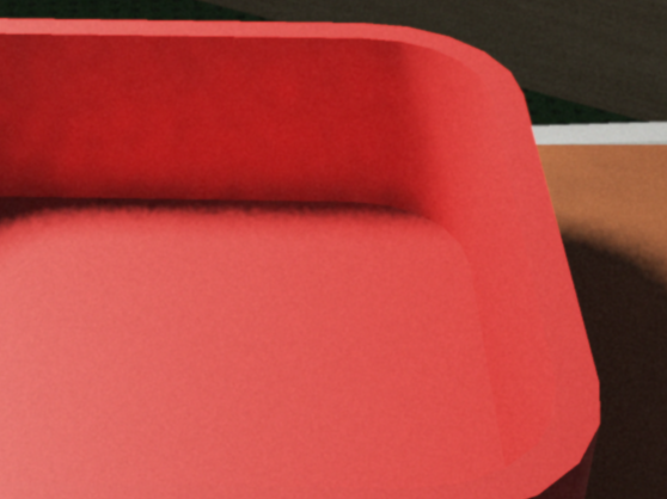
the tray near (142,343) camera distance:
33 centimetres
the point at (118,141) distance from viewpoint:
36 centimetres
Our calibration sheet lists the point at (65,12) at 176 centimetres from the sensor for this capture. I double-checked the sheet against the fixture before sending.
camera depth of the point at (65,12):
176 centimetres
